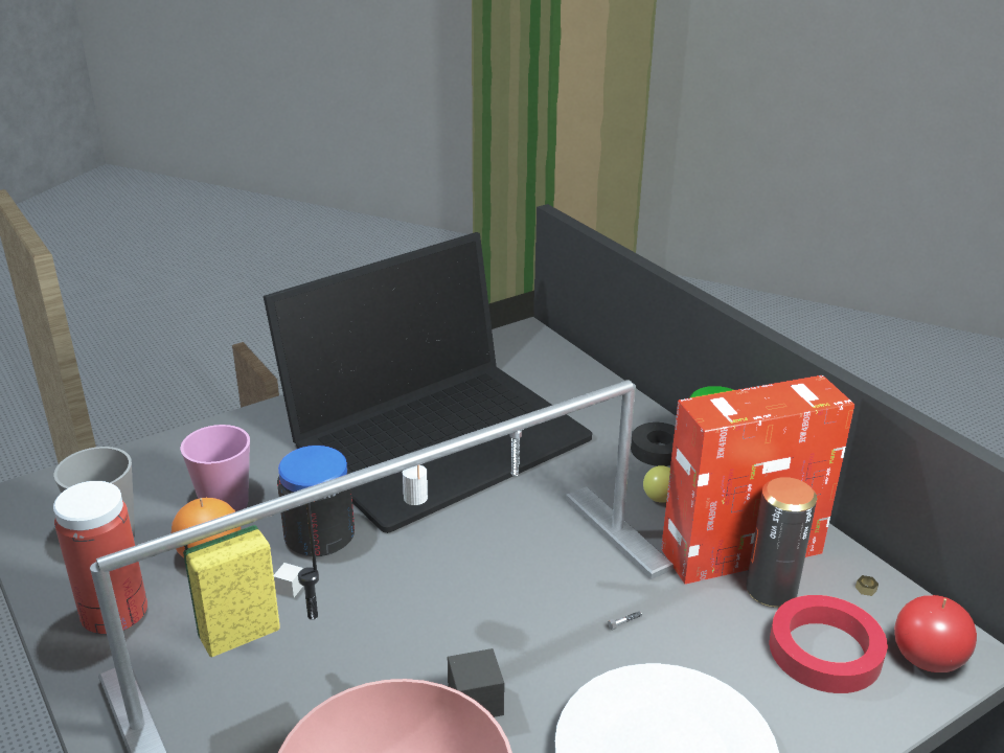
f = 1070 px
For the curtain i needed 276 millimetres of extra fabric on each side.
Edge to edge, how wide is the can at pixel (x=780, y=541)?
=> roughly 51 millimetres
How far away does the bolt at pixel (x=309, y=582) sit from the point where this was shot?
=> roughly 976 millimetres
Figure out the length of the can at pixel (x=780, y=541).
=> roughly 139 millimetres
